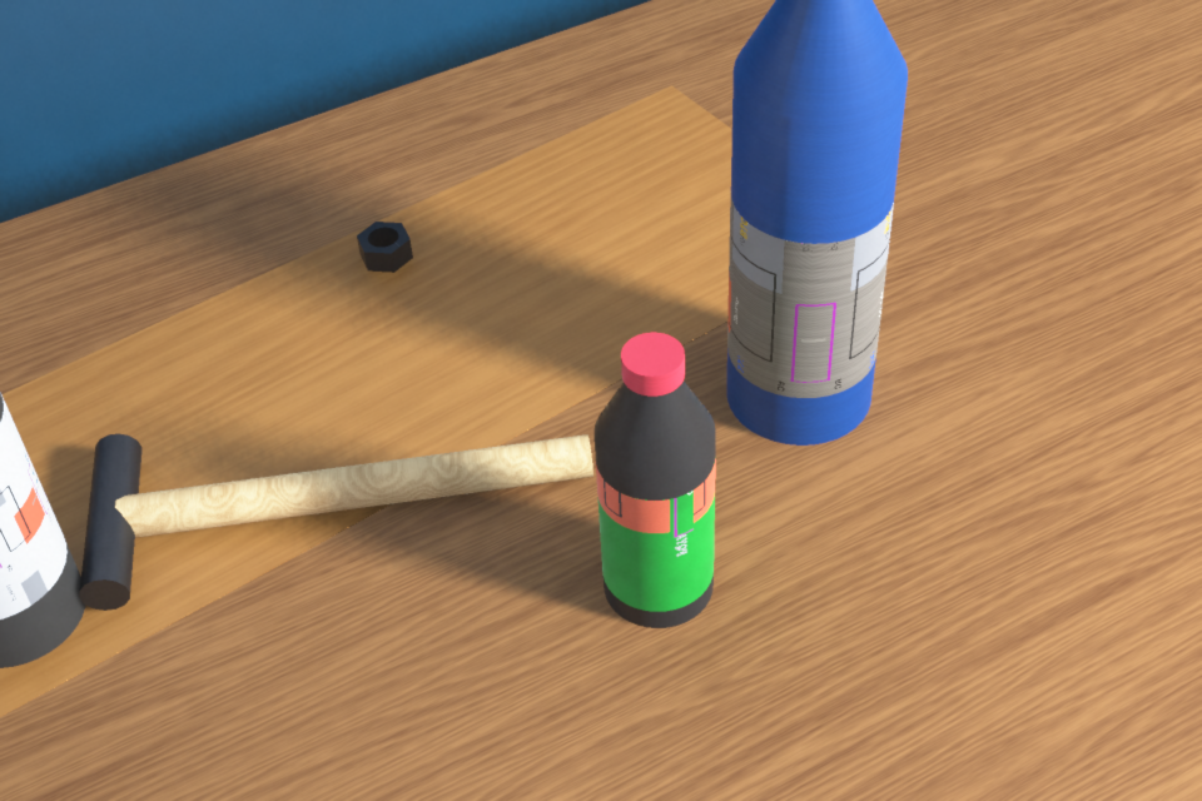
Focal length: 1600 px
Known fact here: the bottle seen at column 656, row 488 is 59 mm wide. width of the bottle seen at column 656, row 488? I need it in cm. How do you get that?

Physical size = 5.9 cm (given)
No estimate is needed, so the answer is 5.9 cm.
